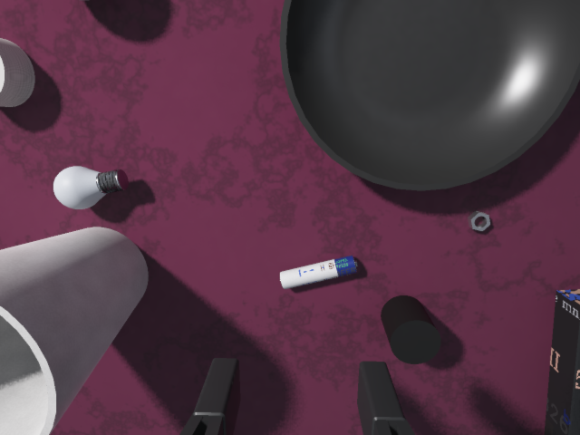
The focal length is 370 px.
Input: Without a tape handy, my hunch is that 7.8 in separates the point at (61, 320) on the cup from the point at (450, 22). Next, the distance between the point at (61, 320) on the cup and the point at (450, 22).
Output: The distance is about 8.6 in.
